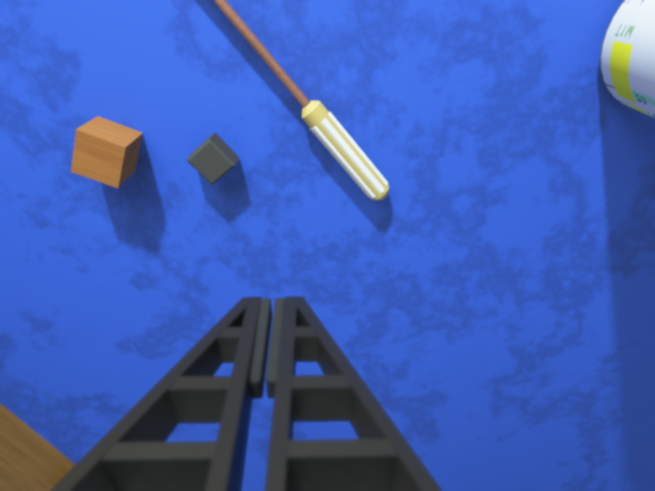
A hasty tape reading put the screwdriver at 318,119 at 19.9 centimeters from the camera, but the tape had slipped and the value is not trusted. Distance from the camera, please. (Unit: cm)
22.9

